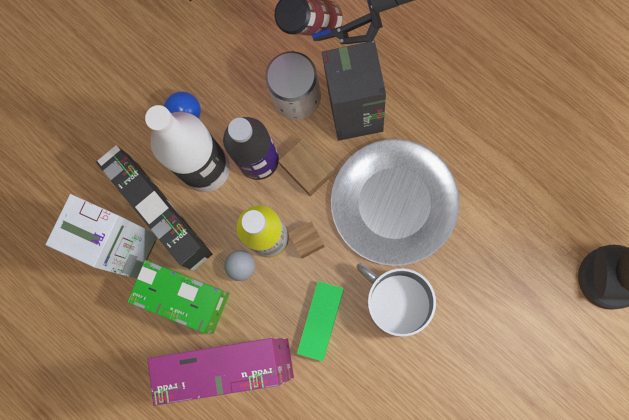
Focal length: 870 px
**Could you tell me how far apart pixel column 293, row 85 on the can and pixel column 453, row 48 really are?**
27.4 cm

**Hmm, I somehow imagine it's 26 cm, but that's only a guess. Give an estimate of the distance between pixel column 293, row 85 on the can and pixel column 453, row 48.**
27.4 cm

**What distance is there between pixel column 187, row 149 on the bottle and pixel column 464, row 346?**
49.3 cm

